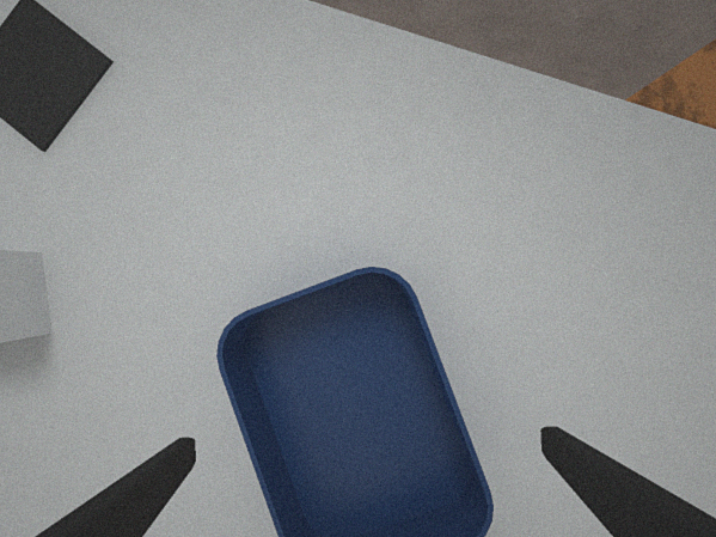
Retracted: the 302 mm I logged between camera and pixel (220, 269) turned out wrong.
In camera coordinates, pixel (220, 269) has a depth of 255 mm.
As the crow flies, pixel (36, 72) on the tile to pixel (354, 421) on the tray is 337 mm.
